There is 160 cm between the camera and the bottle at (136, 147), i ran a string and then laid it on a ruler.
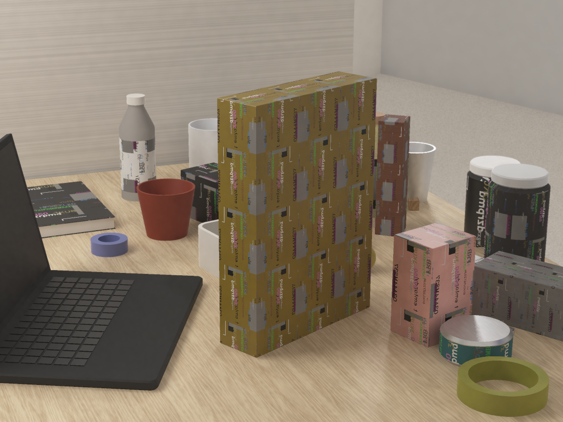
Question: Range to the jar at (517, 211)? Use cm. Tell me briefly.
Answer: 132 cm from the camera.

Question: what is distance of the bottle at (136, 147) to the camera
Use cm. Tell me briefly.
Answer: Depth: 160 cm.

